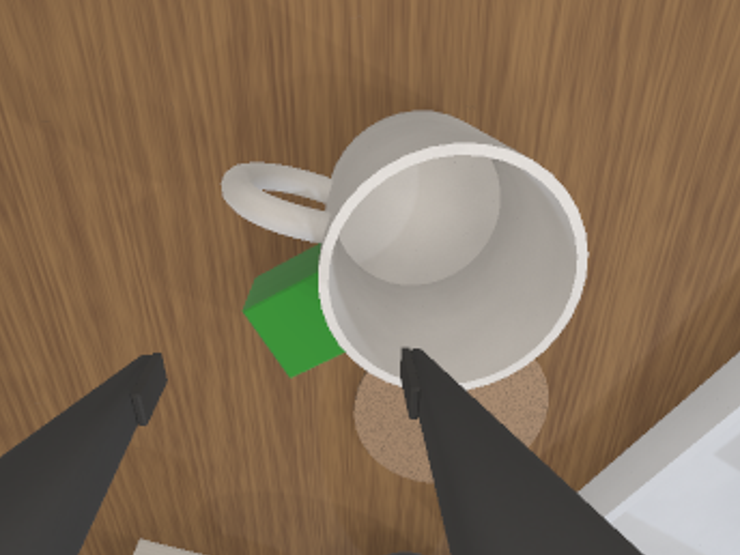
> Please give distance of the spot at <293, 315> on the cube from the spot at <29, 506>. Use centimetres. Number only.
14.5
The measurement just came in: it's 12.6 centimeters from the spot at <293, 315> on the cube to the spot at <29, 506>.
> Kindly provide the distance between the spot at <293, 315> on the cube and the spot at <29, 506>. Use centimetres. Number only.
12.6
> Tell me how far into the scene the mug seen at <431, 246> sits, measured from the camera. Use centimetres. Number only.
20.6
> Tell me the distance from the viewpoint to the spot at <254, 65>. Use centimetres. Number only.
18.2
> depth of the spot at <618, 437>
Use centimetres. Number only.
25.2
